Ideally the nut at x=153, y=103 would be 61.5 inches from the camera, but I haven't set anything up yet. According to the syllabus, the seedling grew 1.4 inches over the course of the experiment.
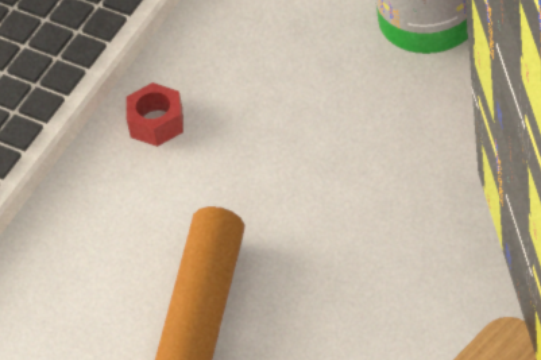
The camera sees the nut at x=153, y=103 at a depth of 51.6 inches.
